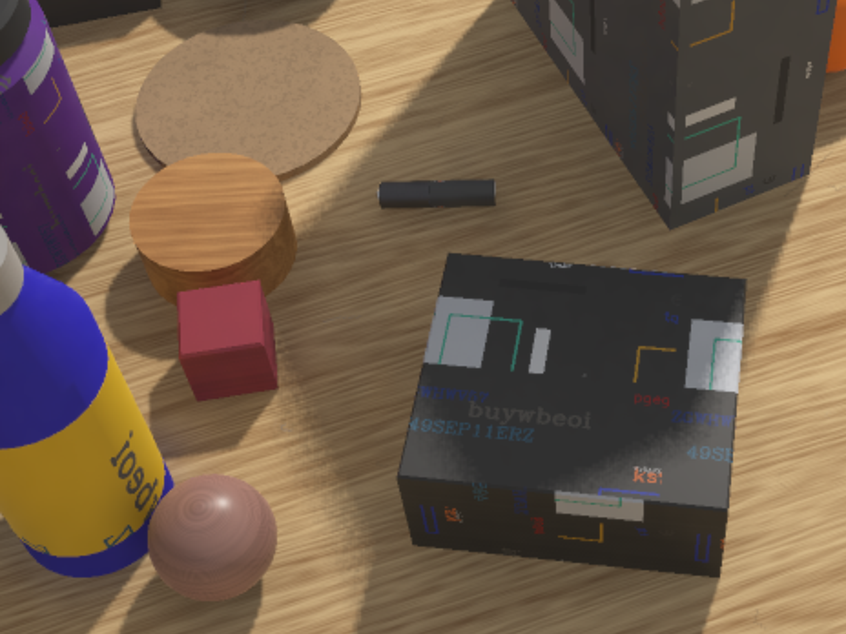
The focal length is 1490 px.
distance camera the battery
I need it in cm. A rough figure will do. about 56 cm
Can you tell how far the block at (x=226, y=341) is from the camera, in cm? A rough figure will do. about 50 cm
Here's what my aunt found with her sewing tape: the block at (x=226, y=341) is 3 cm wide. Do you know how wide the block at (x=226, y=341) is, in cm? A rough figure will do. 3 cm
